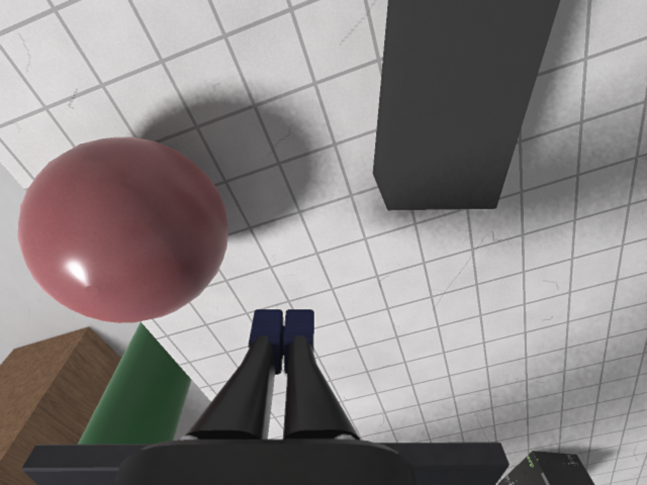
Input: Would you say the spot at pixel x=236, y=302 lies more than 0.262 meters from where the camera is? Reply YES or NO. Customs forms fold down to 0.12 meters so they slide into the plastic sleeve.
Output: NO.
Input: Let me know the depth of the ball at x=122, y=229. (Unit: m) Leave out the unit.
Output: 0.103
